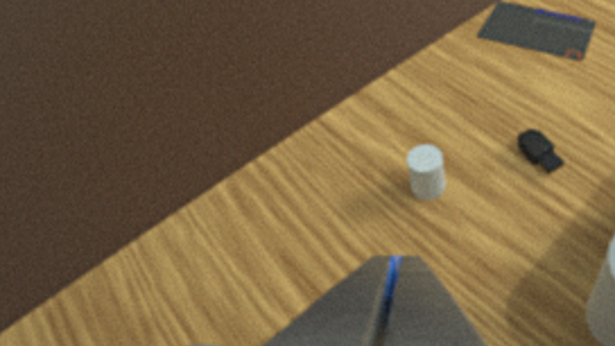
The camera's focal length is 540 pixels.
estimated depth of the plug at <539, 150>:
297 mm.
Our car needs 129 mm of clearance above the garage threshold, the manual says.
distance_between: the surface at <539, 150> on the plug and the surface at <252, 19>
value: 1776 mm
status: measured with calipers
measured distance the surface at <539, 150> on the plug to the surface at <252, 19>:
1776 mm.
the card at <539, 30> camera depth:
375 mm.
